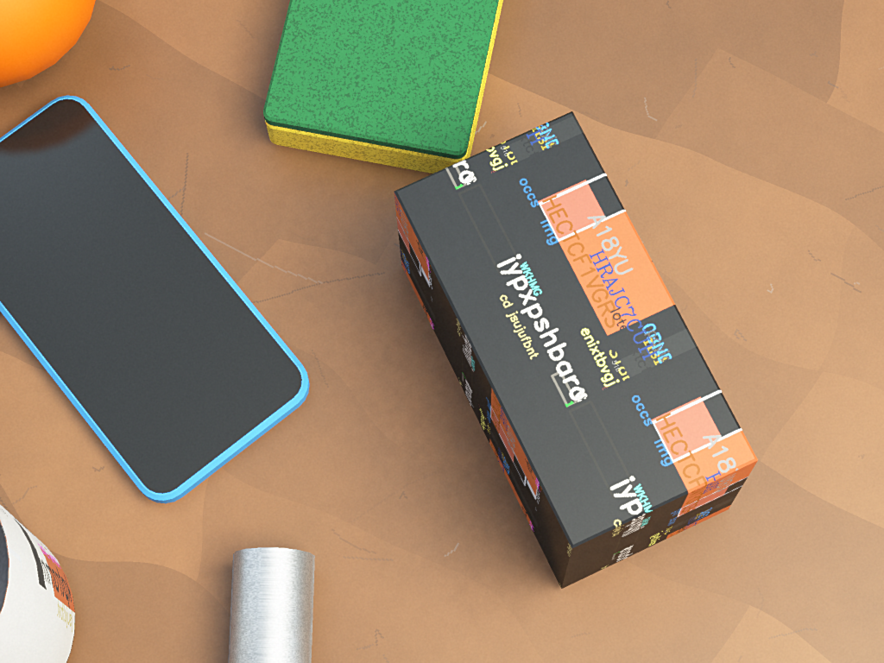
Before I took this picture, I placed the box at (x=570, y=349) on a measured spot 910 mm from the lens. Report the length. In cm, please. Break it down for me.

Distance: about 91.0 cm (your figure)
Edge pixels: (476, 154), (666, 538)
Span in the image = sqrt((666 - 476)^2 + (538 - 154)^2) = 428 px
Focal length: about 2050 px
Actual span = distance * span in the image / focal length = 91.0 * 428 / 2050 = 19.0 cm
